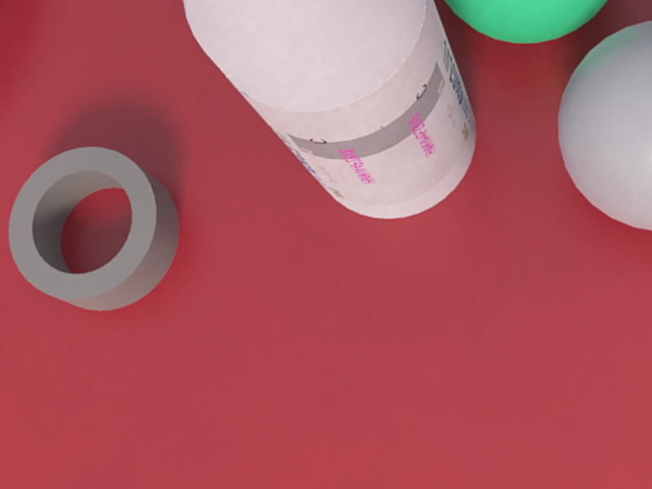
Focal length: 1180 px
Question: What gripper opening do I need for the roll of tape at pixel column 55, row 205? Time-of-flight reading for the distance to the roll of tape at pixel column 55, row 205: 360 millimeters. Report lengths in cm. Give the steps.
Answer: Distance = 36.0 cm (as stated)
Edge pixels: (19, 191), (169, 266)
Apparent size = sqrt((169 - 19)^2 + (266 - 191)^2) = 168 px
True size = distance * apparent size / focal length = 36.0 * 168 / 1180 = 5.1 cm
